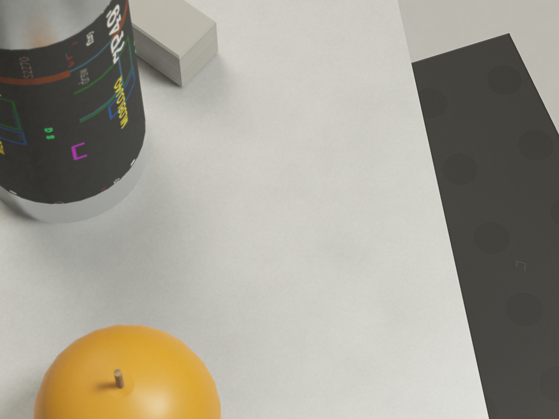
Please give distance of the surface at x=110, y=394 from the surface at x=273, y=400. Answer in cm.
7.8
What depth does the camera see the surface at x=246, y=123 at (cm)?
68
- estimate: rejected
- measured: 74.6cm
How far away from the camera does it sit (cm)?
74.6
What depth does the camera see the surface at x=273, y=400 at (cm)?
69
